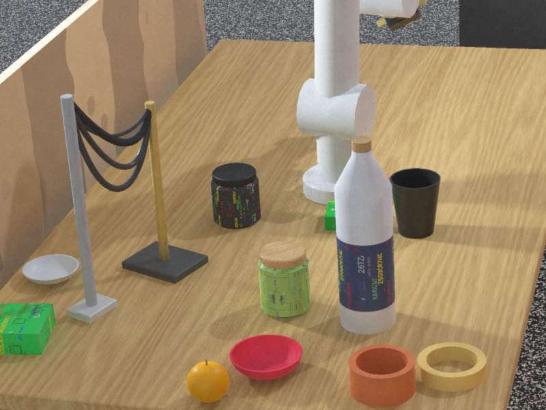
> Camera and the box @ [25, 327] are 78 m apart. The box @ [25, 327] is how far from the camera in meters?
78 m can't be right. It looks like about 2.4 m.
